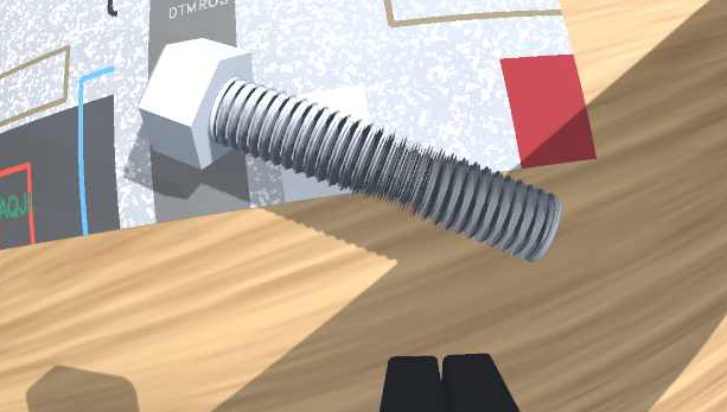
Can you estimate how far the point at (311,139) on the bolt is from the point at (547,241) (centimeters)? It's about 6.3cm.
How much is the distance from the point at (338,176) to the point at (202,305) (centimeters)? 6.2cm
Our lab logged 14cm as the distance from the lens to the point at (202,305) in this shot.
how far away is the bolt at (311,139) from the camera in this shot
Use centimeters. The camera is 11.5cm from the bolt at (311,139).
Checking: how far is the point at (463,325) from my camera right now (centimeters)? That's 13.6cm.
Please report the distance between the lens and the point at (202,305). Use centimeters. Depth: 14cm.
